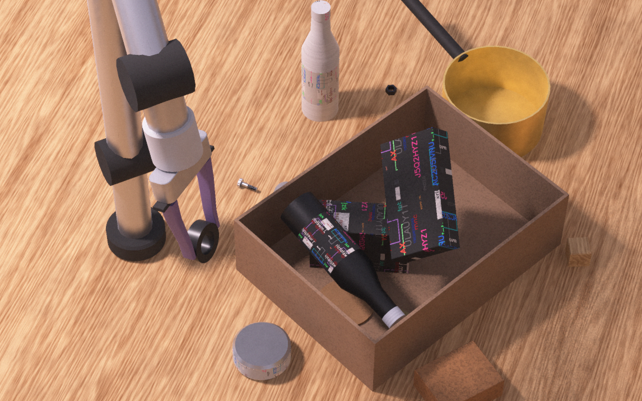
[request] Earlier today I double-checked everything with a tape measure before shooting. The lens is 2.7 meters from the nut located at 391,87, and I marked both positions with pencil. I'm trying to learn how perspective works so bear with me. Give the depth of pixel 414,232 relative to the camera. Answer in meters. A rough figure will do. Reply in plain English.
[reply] 2.4 meters.
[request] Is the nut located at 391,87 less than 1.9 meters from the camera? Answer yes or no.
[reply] no
